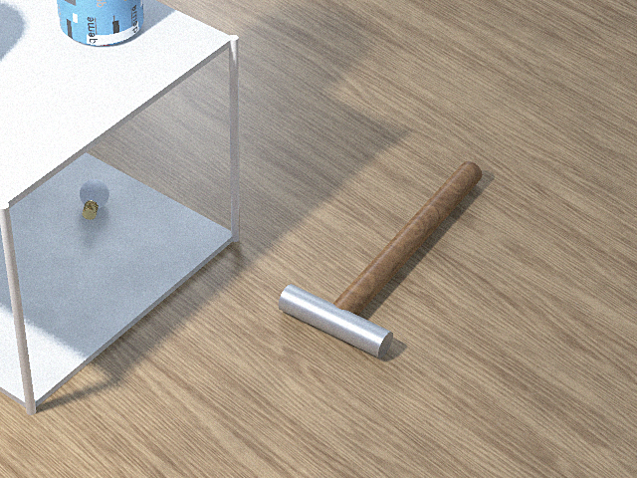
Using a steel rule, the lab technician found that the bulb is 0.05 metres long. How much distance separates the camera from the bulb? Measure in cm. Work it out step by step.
Actual size ≈ 5.0 cm, as given
Endpoints: (94, 179), (94, 218)
Size in pixels = 218 − 179 = 39 px
Focal length ≈ 1670 px
Depth = focal length × actual size ÷ size in pixels = 1670 × 5.0 ÷ 39 = 214.1 cm
